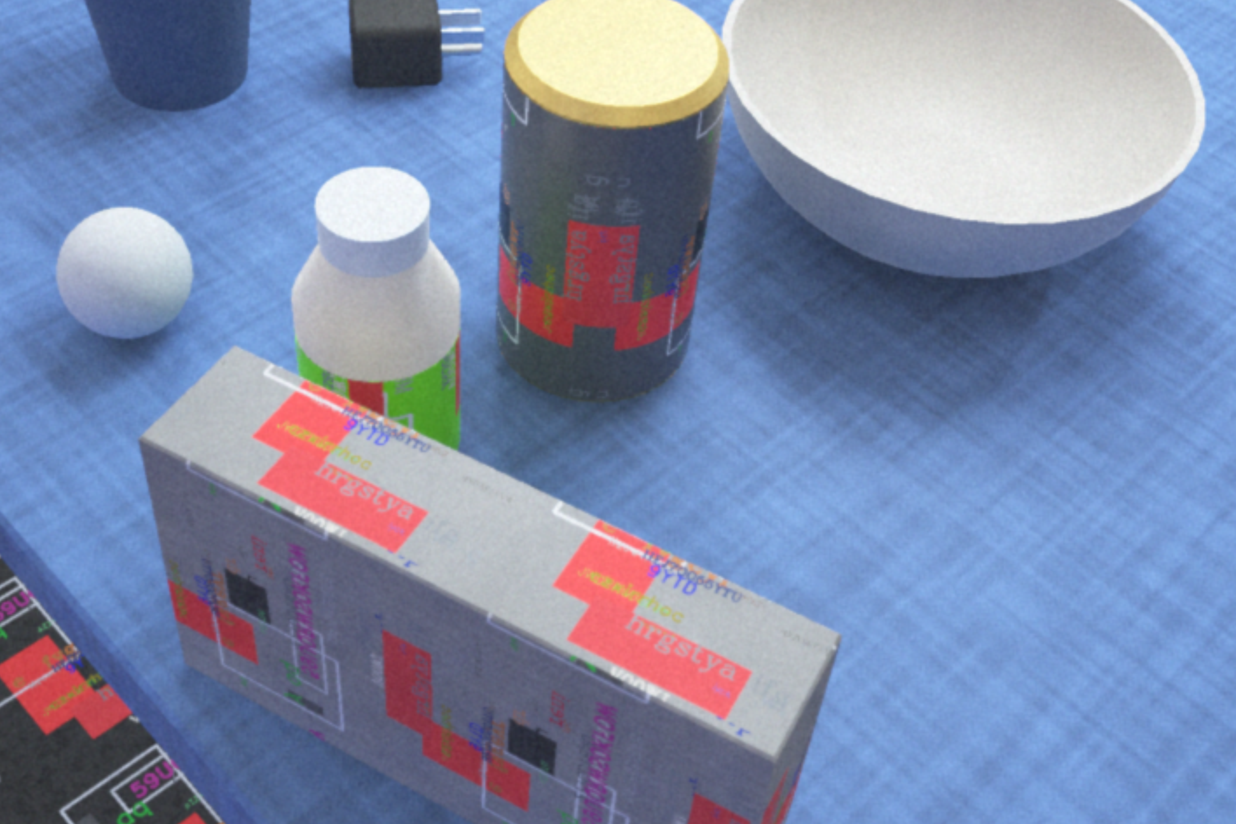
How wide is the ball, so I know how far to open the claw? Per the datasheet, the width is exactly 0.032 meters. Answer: 0.032 meters
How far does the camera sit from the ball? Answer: Depth: 0.394 meters.
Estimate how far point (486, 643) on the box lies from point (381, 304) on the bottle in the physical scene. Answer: Straight line: 0.084 meters.
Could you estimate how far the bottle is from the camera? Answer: 0.334 meters.
